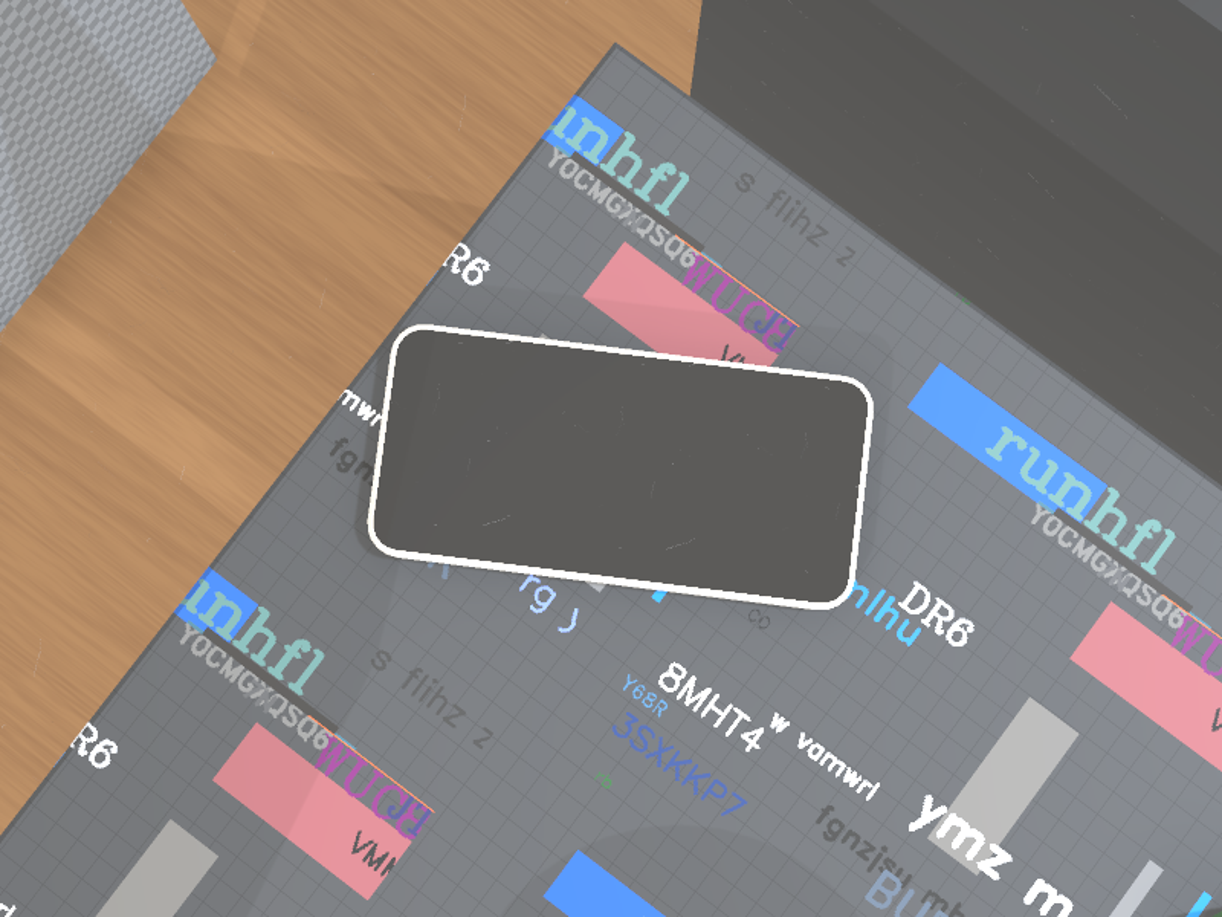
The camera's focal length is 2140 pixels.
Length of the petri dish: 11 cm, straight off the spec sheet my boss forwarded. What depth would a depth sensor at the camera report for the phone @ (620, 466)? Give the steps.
True size ≈ 15.8 cm
Edges: (379, 436), (863, 497)
Size in pixels = √((863 − 379)² + (497 − 436)²) = 488 px
Distance from the camera = focal length × true size ÷ size in pixels = 2140 × 15.8 ÷ 488 = 69.3 cm
